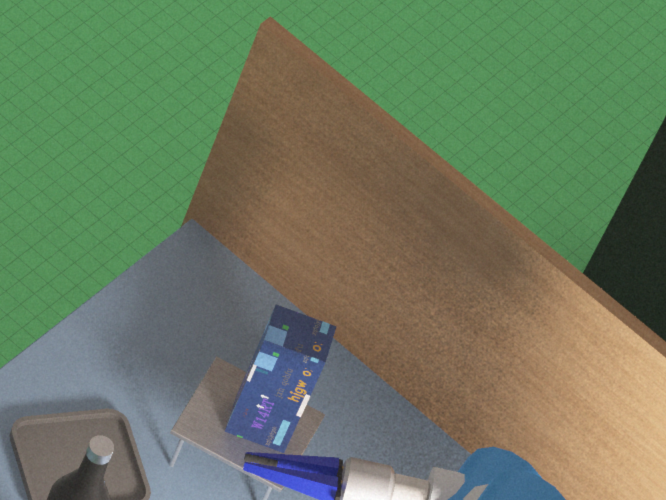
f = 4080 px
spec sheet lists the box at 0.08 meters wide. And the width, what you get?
0.08 meters wide.
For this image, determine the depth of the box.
The depth is 4.77 meters.
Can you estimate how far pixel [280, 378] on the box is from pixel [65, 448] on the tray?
Straight line: 0.3 meters.
